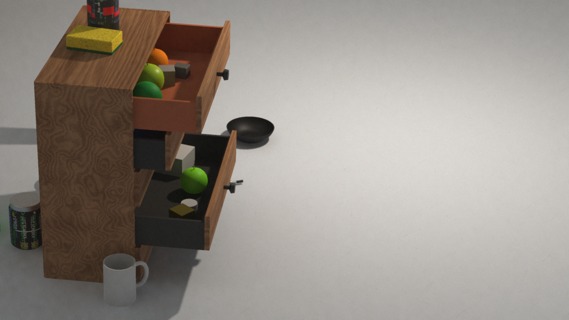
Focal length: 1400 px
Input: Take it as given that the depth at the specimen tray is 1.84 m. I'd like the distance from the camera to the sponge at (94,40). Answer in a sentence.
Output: It's roughly 3.27 m from the lens.
